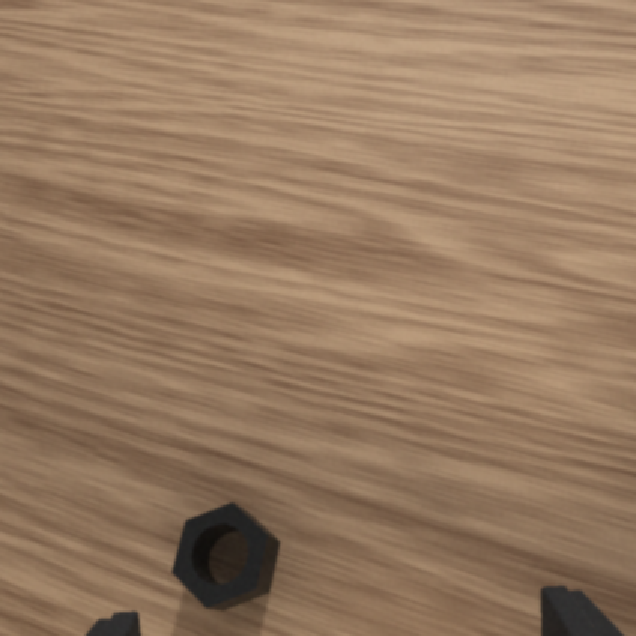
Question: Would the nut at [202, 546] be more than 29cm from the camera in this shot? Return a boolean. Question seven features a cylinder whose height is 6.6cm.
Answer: False

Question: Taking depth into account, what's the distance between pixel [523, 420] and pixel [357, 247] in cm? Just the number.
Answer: 8.3

